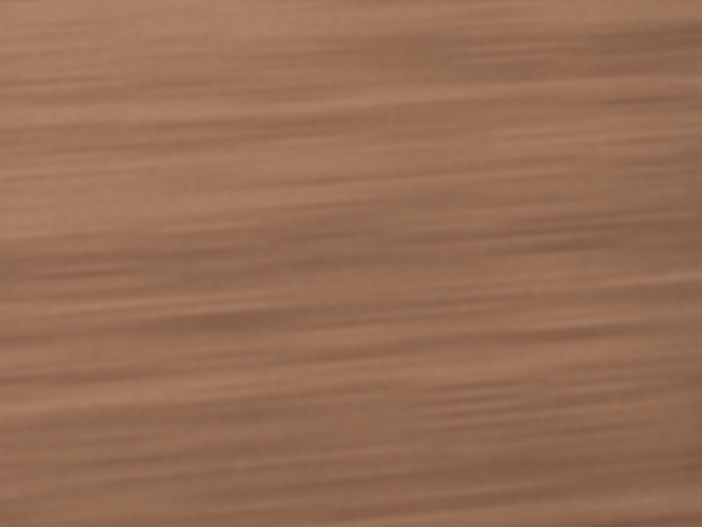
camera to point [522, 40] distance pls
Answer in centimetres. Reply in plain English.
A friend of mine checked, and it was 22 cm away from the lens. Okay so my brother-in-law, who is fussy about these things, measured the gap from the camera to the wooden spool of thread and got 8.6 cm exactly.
That's 22 cm.

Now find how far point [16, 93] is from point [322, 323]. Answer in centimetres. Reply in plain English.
4.5 cm

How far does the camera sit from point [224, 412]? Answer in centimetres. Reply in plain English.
It's 18.9 cm away.

